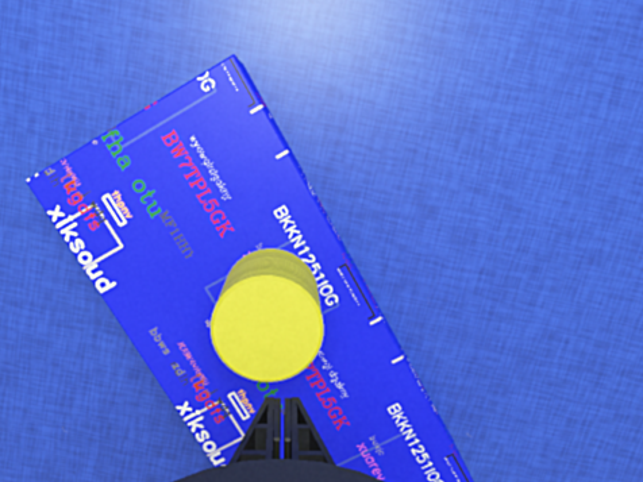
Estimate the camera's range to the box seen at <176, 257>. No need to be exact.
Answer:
I'd estimate 24 centimeters.
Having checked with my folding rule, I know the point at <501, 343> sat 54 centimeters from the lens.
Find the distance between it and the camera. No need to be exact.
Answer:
Based on your figure, 54 centimeters.
